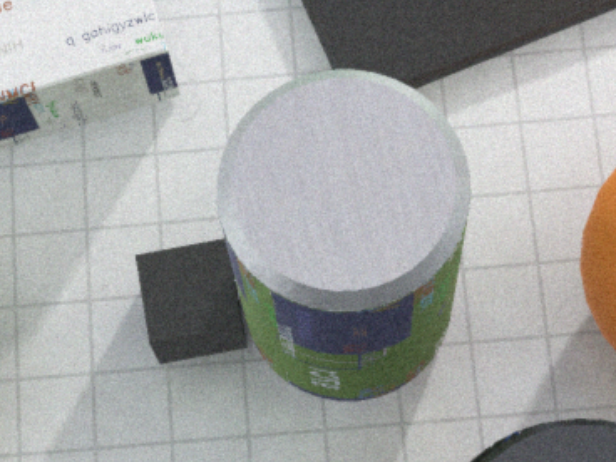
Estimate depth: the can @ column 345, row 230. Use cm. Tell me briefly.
About 45.8 centimeters from the camera.
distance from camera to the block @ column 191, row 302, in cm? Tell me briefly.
Roughly 55.1 centimeters.
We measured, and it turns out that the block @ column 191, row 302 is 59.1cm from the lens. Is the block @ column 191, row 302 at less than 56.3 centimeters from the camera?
no
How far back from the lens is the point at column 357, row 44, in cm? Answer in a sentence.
The depth is 63.8 centimeters.
